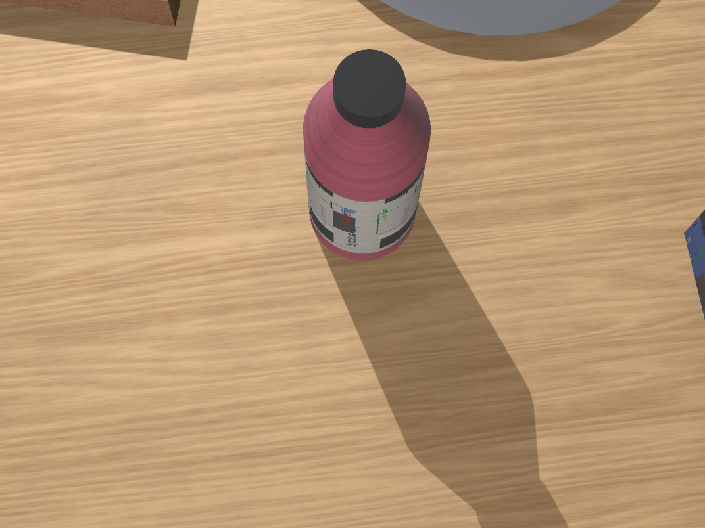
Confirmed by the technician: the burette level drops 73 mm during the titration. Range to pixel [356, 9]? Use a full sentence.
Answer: The distance between the lens and pixel [356, 9] is 741 mm.
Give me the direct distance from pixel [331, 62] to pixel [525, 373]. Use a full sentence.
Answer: The straight-line distance between pixel [331, 62] and pixel [525, 373] is 202 mm.
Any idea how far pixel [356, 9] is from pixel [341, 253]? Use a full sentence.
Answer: Measured point to point, pixel [356, 9] and pixel [341, 253] are 144 mm apart.
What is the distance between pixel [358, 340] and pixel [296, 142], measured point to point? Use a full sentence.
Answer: The straight-line distance between pixel [358, 340] and pixel [296, 142] is 115 mm.
